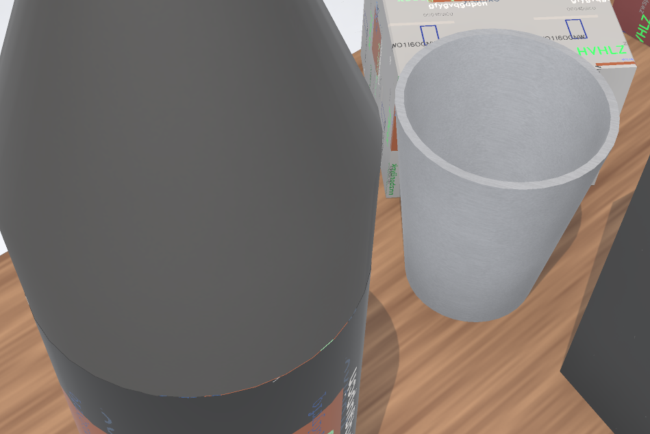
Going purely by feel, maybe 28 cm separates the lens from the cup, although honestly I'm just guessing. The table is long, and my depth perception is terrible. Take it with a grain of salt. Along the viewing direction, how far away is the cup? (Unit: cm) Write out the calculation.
Actual size ≈ 10.6 cm
Opposite edges: (409, 281), (547, 38)
Size in the image = sqrt((547 - 409)^2 + (281 - 38)^2) = 279 px
Focal length ≈ 990 px
Distance from the camera = focal length * actual size / size in the image = 990 * 10.6 / 279 = 37.6 cm
